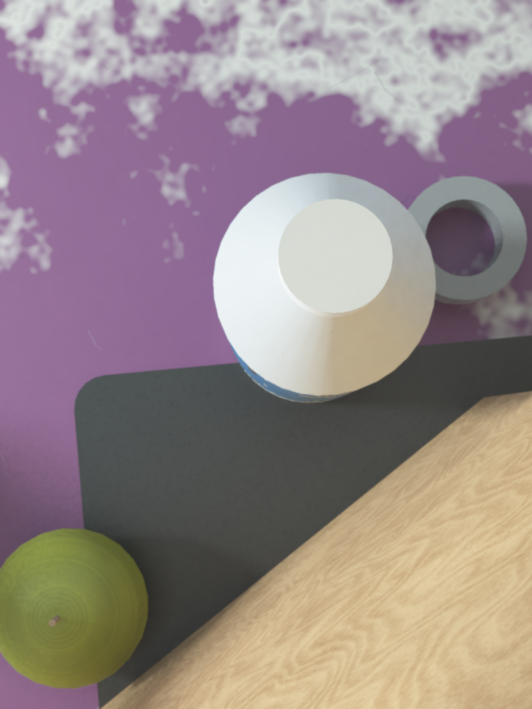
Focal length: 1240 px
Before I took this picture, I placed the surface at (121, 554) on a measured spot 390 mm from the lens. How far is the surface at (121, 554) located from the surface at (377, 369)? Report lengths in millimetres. Measured in 3D, the distance from the surface at (121, 554) to the surface at (377, 369) is 128 mm.
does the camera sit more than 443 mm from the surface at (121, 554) No.
